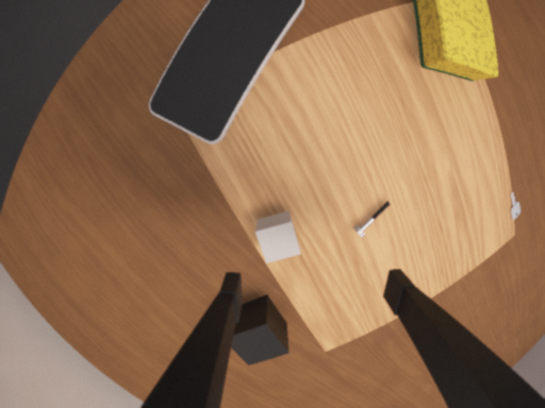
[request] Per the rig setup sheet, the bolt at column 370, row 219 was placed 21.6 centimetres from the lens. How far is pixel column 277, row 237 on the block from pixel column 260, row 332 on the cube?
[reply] 8.9 centimetres
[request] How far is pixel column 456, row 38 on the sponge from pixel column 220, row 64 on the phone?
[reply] 19.9 centimetres
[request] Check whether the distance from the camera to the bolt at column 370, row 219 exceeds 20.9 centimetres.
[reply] Yes
